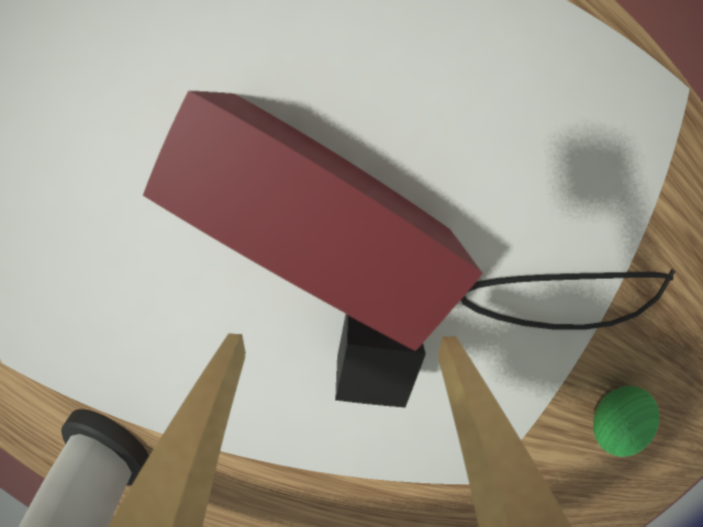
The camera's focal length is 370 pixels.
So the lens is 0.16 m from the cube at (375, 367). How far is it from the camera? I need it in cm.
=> 16 centimeters
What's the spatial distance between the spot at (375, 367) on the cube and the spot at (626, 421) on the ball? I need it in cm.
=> around 19 centimeters
